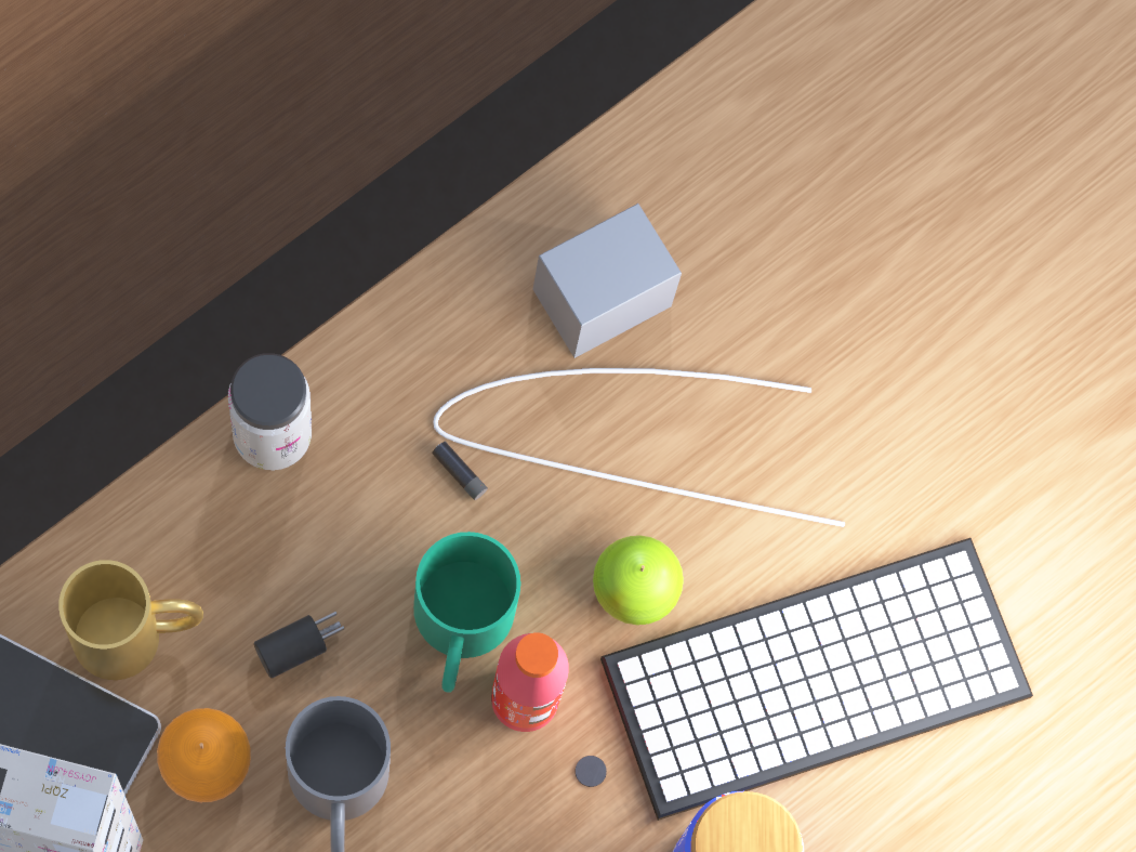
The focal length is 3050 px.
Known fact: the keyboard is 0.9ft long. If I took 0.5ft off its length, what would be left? 0.4ft
